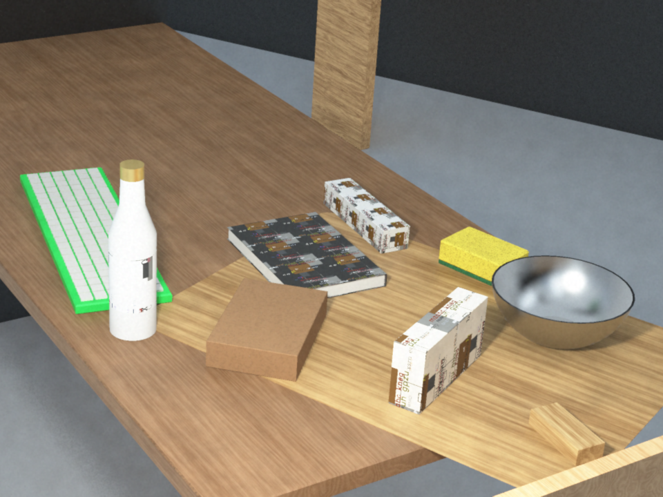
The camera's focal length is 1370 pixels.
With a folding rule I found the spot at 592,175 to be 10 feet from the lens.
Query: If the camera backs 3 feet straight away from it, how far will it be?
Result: 13 feet
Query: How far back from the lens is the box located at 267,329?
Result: approx. 4.4 feet
